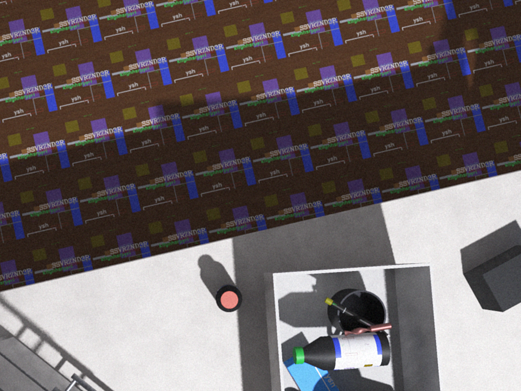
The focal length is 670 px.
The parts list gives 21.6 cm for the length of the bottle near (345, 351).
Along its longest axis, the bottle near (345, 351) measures 21.6 cm.
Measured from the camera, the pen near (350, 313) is 154.4 cm away.
